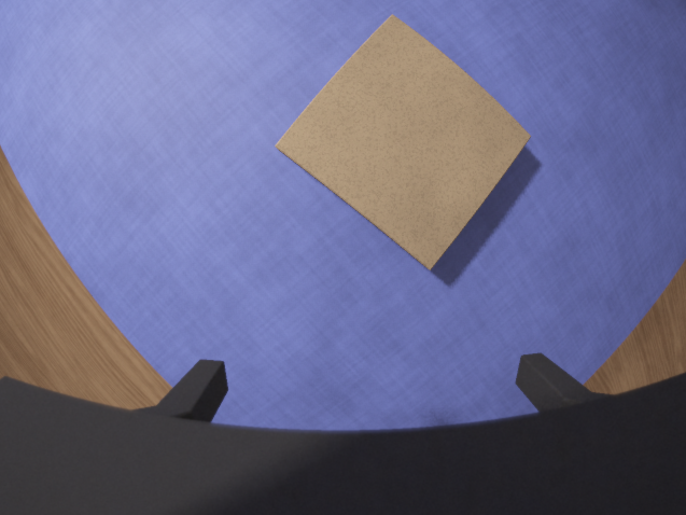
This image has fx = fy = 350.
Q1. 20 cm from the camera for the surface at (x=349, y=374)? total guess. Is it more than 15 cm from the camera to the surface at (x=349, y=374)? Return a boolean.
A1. true

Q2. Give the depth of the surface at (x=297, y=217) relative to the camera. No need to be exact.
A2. 22 cm

